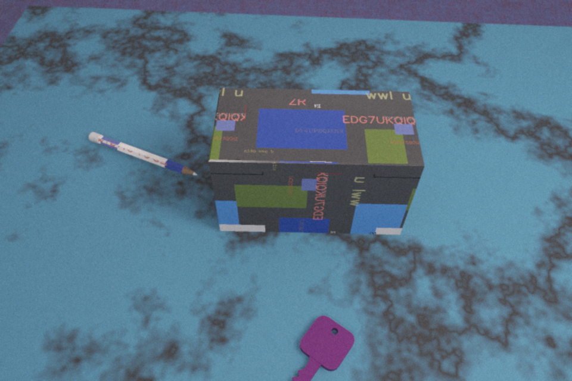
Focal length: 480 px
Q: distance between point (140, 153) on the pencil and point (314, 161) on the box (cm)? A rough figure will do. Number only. 15
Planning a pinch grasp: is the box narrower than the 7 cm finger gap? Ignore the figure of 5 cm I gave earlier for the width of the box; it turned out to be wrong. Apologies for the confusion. no
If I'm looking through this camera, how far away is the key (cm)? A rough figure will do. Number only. 27
